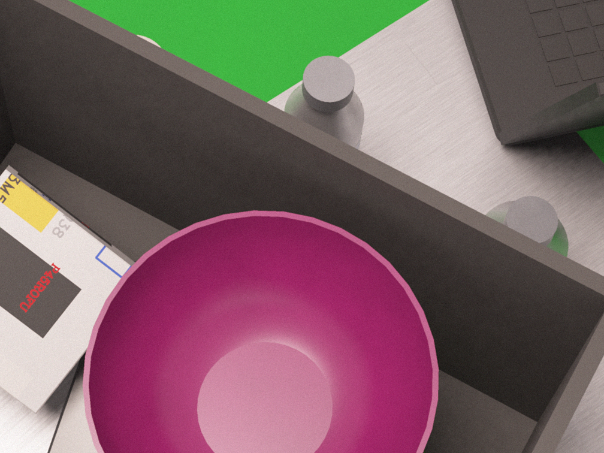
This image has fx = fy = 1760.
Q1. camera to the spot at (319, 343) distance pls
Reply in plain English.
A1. That's 0.97 meters.

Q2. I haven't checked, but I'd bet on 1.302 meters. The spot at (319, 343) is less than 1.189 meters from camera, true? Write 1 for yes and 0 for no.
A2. 1

